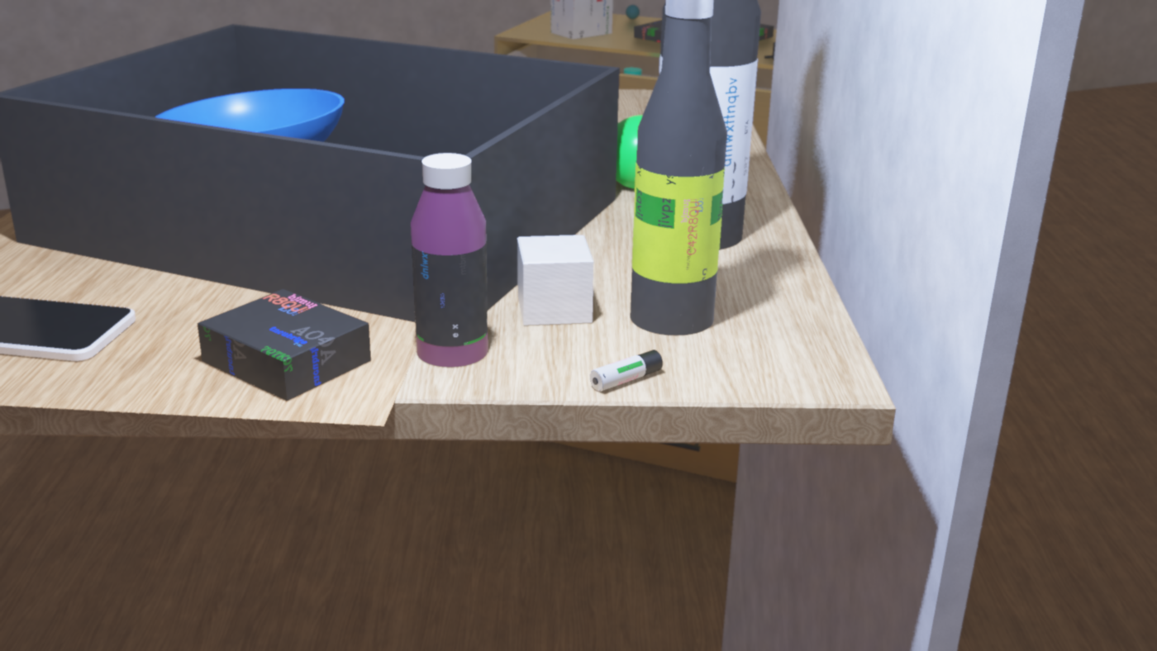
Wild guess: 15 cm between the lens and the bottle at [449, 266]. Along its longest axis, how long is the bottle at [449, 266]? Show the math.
Distance ~ 76.2 cm
Opposite edges: (445, 153), (453, 366)
Size in pixels = sqrt((453 - 445)**2 + (366 - 153)**2) = 213 px
Focal length ~ 1200 px
Actual size = distance * size in pixels / focal length = 76.2 * 213 / 1200 = 13.5 cm
